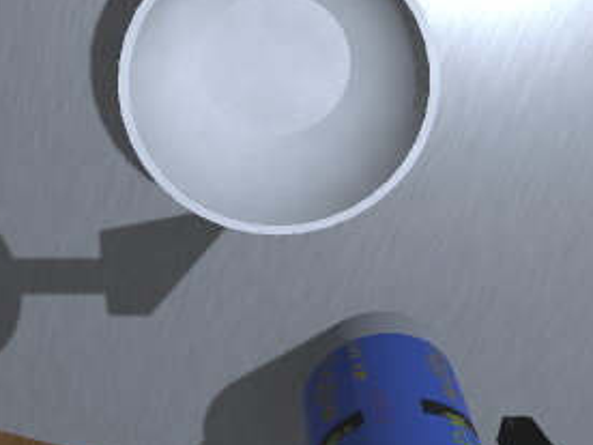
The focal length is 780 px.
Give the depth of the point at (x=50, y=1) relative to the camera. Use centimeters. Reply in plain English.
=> The distance from the camera to the point at (x=50, y=1) is 23.5 cm.
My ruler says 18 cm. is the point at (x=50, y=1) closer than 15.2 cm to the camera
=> nope
